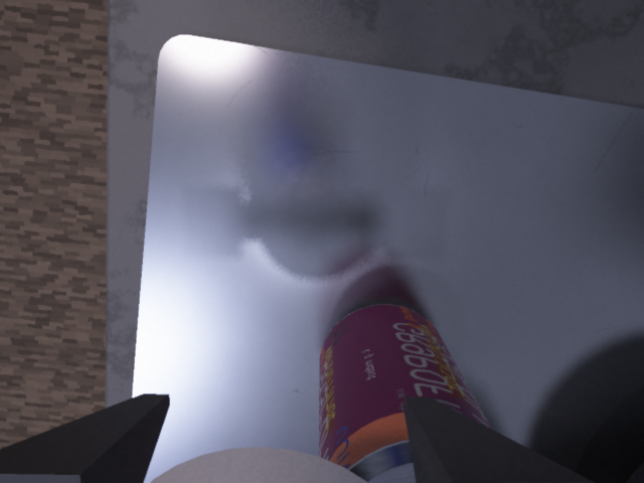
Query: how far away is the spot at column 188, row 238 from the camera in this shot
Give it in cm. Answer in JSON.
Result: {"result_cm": 25.6}
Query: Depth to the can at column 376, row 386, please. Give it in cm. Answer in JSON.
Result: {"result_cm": 18.3}
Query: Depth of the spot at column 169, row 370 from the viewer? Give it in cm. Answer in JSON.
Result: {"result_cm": 27.3}
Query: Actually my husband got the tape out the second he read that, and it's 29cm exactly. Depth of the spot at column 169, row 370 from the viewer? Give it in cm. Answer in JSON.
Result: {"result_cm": 29}
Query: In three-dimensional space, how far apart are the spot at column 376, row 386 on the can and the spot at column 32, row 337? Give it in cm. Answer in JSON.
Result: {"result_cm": 108.6}
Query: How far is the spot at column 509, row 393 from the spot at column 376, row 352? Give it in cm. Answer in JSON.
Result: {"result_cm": 11.7}
